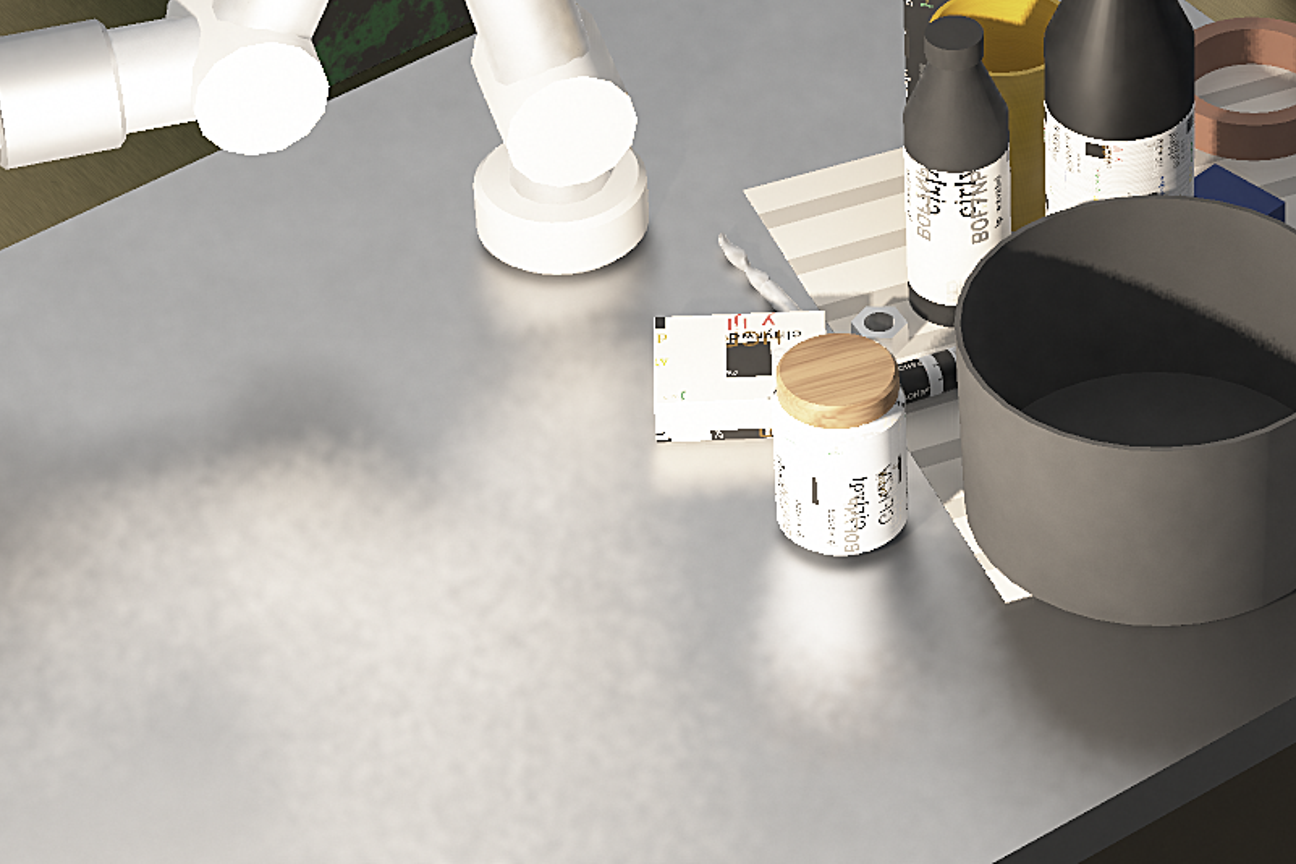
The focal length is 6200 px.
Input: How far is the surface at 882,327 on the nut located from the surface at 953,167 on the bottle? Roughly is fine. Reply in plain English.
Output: roughly 0.1 m
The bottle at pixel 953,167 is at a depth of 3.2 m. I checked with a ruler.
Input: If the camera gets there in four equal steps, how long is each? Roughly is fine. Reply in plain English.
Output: That comes to 0.8 m.
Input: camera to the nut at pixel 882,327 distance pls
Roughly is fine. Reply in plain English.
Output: That's 3.3 m.
